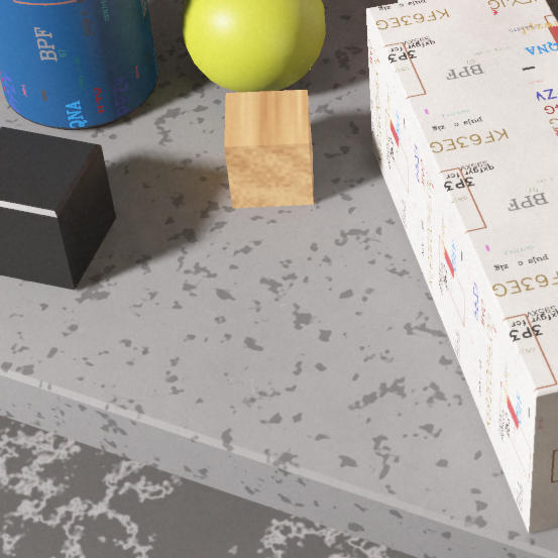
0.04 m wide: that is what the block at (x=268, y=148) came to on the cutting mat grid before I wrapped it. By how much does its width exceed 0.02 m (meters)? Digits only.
0.02
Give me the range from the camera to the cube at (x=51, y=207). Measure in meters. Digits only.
0.76
